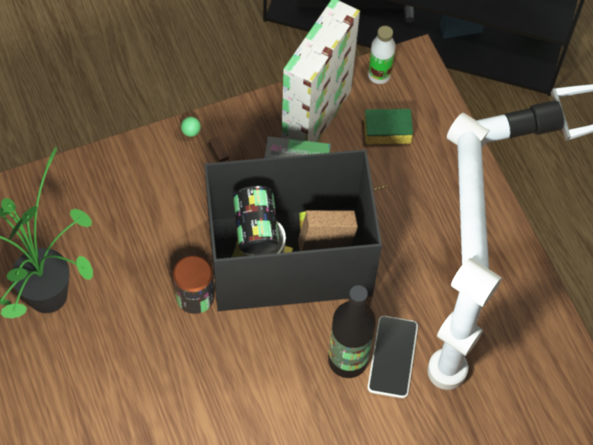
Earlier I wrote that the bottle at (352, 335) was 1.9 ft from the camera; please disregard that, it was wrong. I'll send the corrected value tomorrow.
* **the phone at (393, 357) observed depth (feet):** 8.2
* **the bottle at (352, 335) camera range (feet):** 7.6
